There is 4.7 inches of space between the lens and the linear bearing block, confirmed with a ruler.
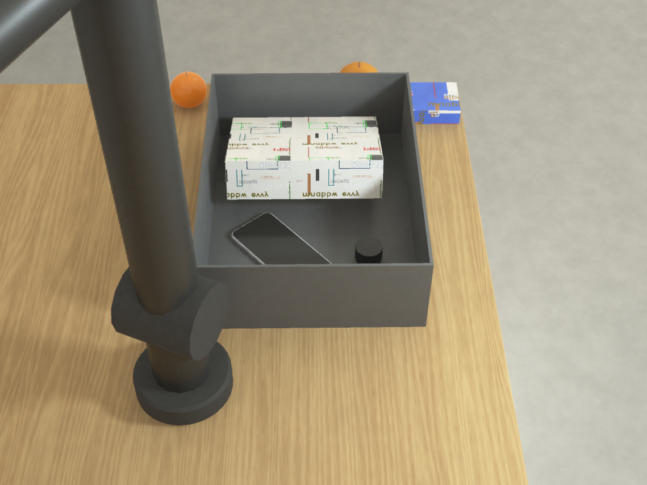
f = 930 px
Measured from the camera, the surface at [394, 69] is 119.4 inches away.
